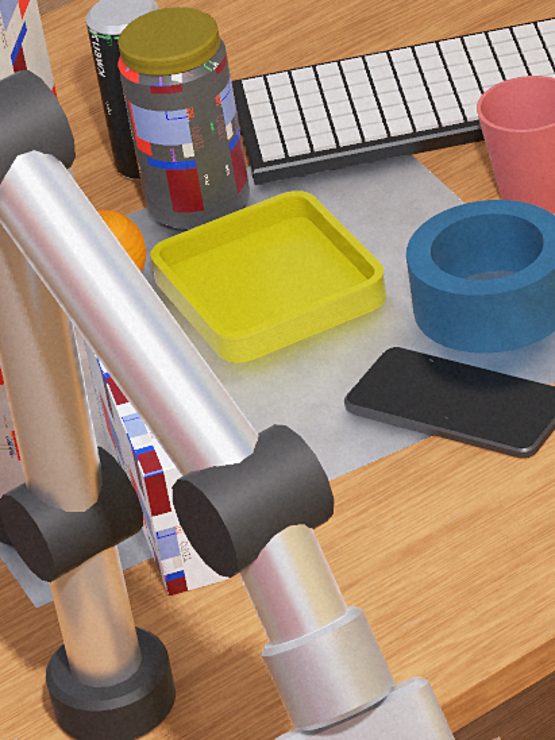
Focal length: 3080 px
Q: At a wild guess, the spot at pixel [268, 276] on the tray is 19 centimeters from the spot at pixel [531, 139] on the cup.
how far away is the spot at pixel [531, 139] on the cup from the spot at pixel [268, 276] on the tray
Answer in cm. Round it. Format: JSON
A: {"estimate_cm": 21}
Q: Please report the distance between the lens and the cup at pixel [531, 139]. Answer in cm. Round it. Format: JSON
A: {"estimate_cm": 211}
